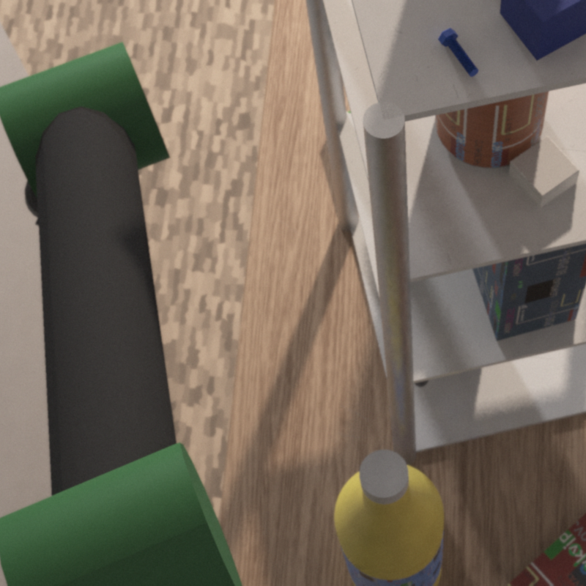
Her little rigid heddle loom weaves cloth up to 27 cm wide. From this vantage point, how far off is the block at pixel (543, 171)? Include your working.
Real size ≈ 3.1 cm
Edges: (524, 189), (563, 154)
Apparent size = sqrt((563 - 524)^2 + (189 - 154)^2) = 52 px
Focal length ≈ 1270 px
Distance = focal length * real size / apparent size = 1270 * 3.1 / 52 = 75.7 cm
